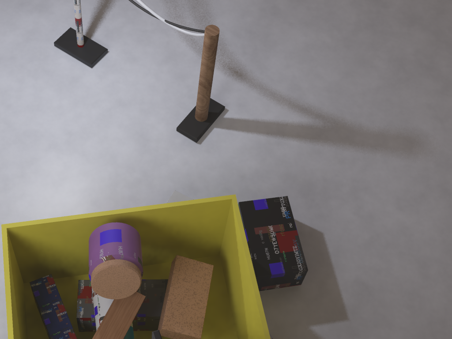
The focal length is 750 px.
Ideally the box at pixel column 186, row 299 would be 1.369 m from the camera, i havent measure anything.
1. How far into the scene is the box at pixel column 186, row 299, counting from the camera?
1.266 m
